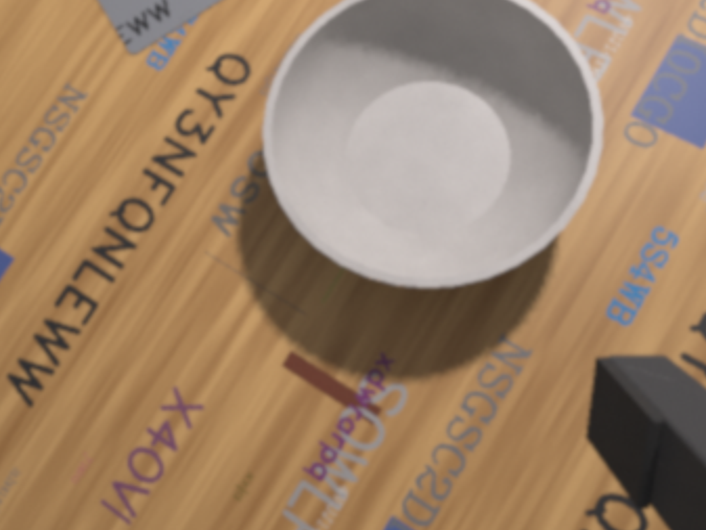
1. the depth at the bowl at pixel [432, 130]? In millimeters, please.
328
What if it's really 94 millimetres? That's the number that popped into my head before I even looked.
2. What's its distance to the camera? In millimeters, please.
328
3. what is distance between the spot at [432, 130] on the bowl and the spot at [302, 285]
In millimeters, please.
77
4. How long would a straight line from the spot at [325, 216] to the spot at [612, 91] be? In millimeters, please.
118
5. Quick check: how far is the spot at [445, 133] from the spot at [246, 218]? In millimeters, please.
83
